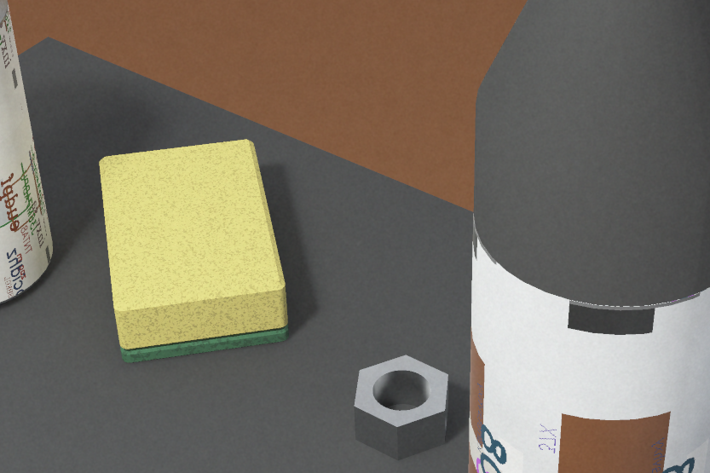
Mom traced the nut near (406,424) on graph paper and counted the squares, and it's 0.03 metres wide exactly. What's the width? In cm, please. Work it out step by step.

True span = 3.0 cm (from the question)
So the width is 3.0 cm.
